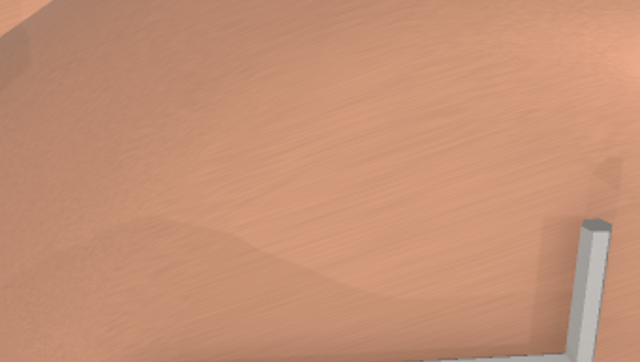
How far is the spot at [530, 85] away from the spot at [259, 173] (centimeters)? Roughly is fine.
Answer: 4
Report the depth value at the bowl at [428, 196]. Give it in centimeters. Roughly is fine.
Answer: 18
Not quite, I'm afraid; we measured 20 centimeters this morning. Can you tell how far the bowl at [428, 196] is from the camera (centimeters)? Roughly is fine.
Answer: 20
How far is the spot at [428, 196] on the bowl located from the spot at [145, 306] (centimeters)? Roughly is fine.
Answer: 5
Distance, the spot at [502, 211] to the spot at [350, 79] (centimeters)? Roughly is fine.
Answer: 4
